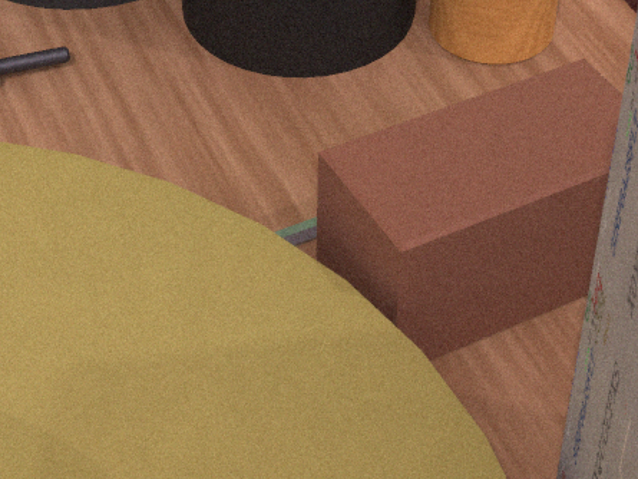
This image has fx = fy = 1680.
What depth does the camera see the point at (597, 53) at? 0.42 meters
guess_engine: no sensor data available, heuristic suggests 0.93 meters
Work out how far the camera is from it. 0.42 meters
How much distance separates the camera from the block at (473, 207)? 0.32 meters
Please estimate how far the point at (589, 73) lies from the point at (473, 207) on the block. 0.05 meters
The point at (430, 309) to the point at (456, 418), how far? 0.03 meters
